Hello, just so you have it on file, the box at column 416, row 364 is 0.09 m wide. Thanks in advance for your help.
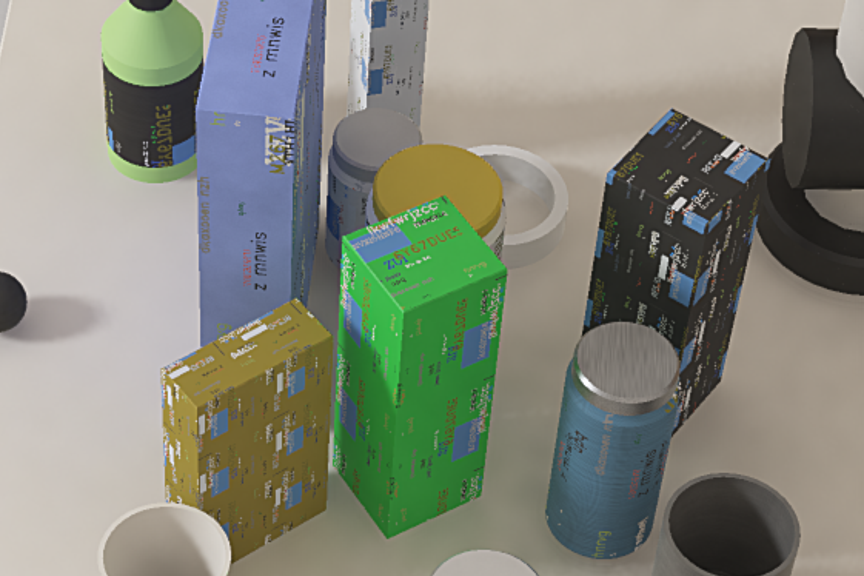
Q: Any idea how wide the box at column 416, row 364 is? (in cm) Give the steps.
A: True span = 9.0 cm (from the question)
So the width is 9.0 cm.
